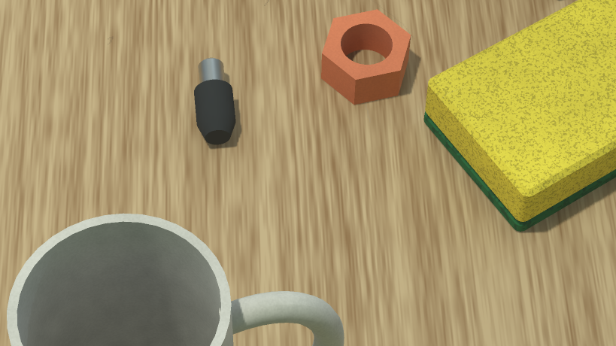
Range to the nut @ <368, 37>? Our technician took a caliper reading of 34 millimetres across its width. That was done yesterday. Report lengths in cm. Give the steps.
Physical size = 3.4 cm (your figure)
Edges: (325, 45), (406, 68)
Size in pixels = sqrt((406 - 325)^2 + (68 - 45)^2) = 84 px
Focal length ≈ 1650 px
Distance = focal length * physical size / size in pixels = 1650 * 3.4 / 84 = 66.8 cm
